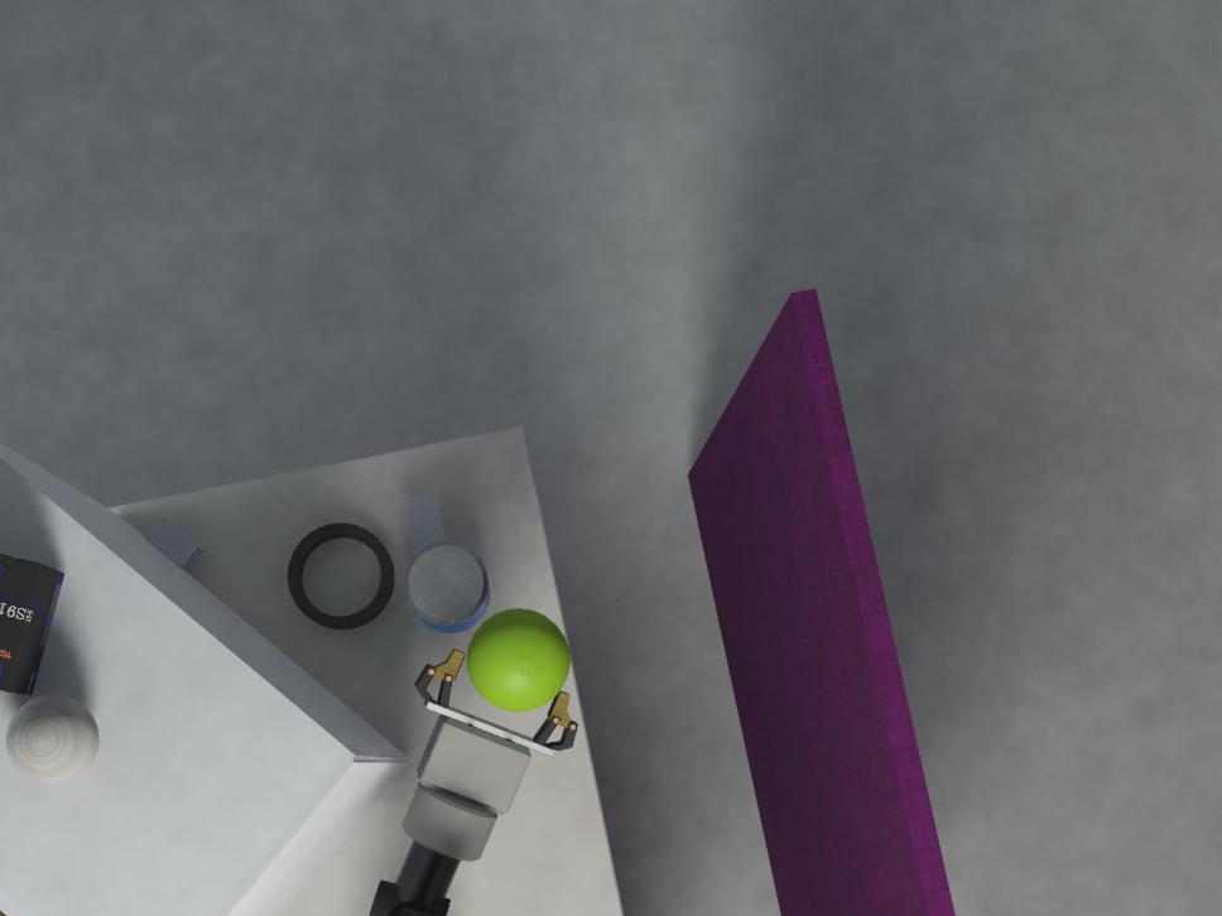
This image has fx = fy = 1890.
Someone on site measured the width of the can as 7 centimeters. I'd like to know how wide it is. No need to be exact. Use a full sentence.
Width-wise, the can comes in at 7 centimeters.
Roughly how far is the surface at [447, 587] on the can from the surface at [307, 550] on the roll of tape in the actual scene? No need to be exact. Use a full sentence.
A string stretched from the surface at [447, 587] on the can to the surface at [307, 550] on the roll of tape would measure 16 centimeters.
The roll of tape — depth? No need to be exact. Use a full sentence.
The roll of tape sits 170 centimeters from the camera.
